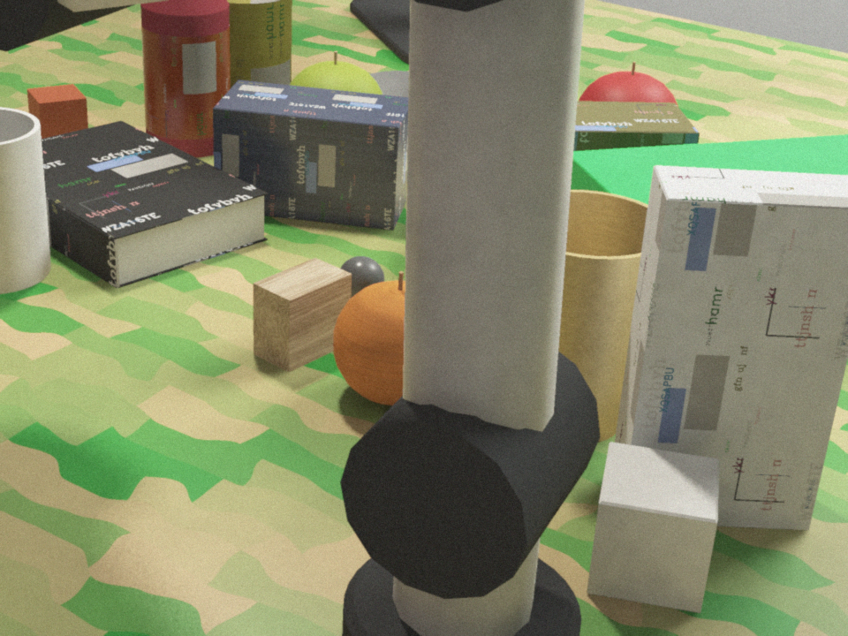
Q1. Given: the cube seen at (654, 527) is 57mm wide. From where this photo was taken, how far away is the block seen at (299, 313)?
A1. 873mm

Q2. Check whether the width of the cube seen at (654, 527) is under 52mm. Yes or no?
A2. no

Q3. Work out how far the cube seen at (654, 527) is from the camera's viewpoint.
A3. 677mm

